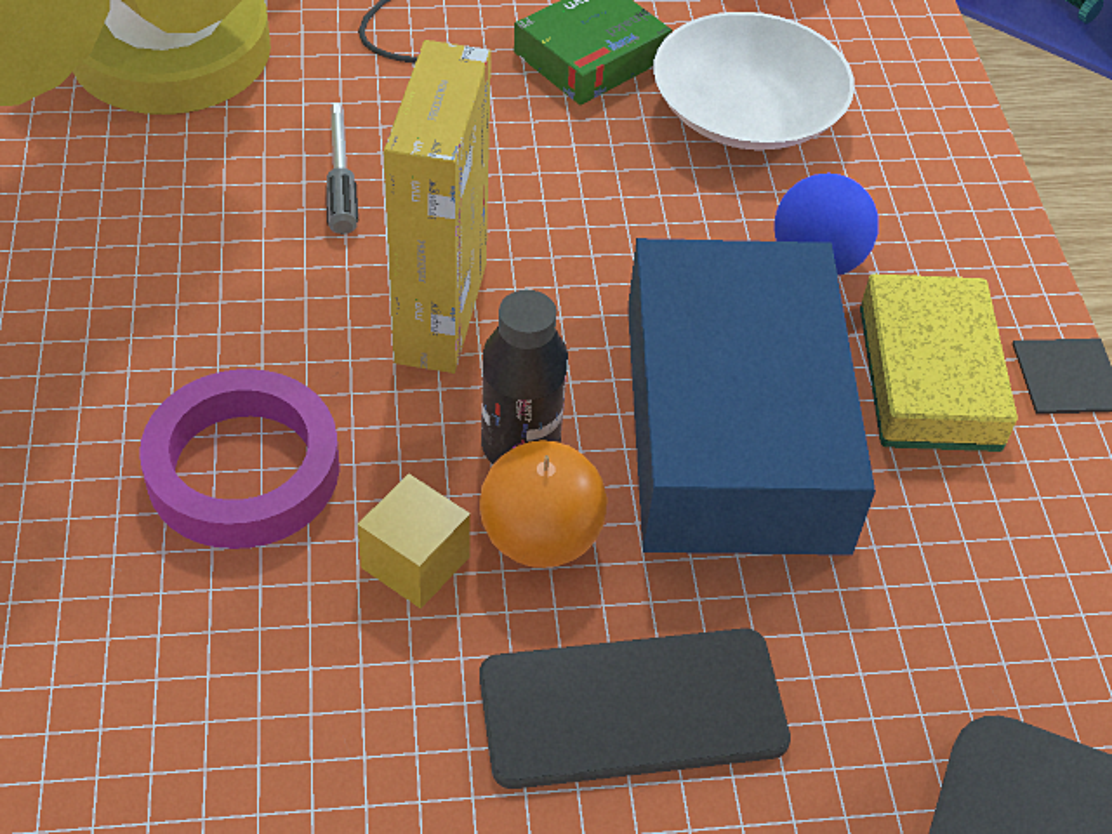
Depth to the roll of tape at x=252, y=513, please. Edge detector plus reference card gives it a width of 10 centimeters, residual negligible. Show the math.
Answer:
Actual size ~ 10.0 cm (from the question)
Edge pixels: (145, 478), (336, 439)
Size in pixels = sqrt((336 - 145)**2 + (478 - 439)**2) = 195 px
Focal length ~ 1570 px
Depth = focal length * actual size / size in pixels = 1570 * 10.0 / 195 = 80.5 cm
